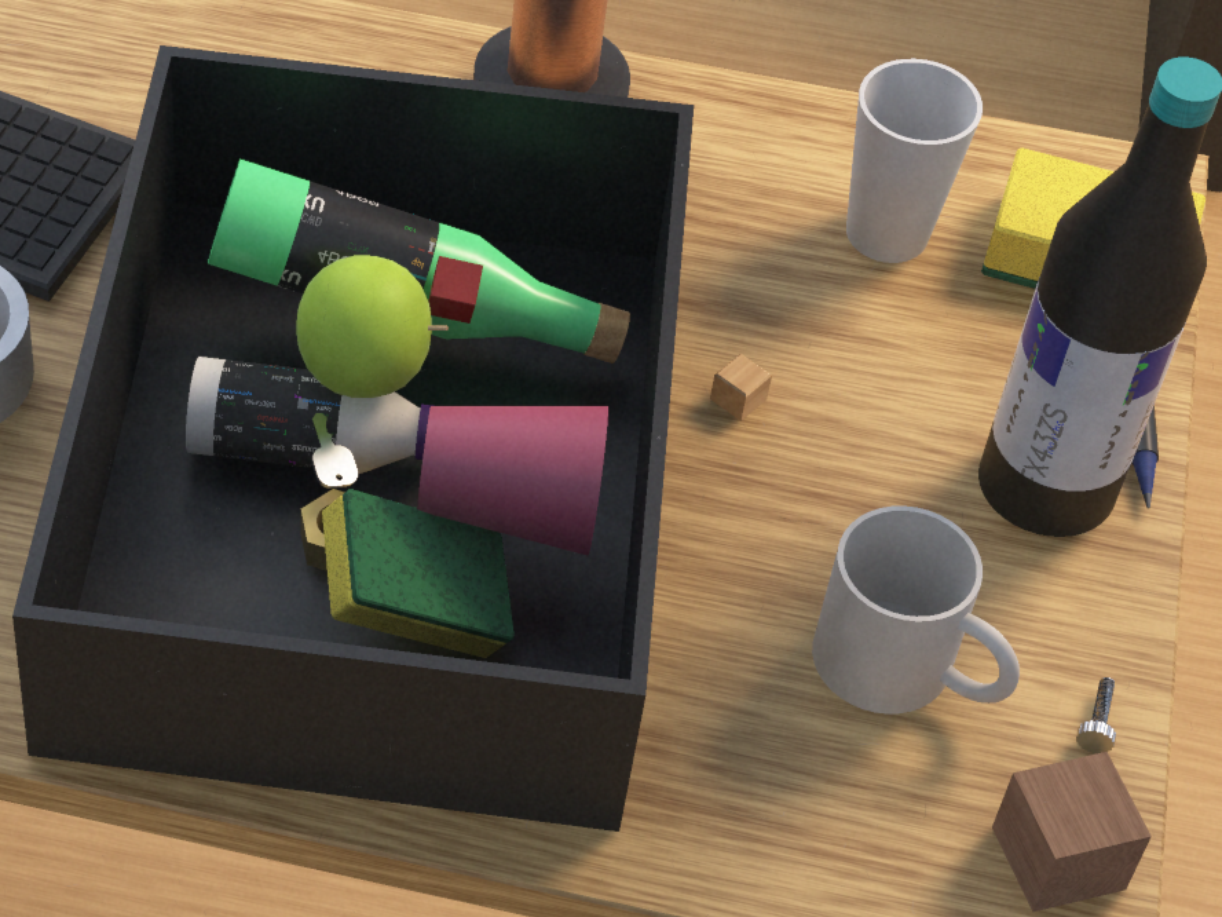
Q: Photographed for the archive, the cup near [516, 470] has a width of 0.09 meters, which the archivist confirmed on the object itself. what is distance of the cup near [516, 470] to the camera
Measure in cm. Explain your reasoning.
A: Actual size = 9.0 cm (given)
Edges: (422, 459), (600, 481)
Size in the image = √((600 − 422)² + (481 − 459)²) = 179 px
Focal length ≈ 2800 px
Distance from the camera = focal length × actual size ÷ size in the image = 2800 × 9.0 ÷ 179 = 140.8 cm
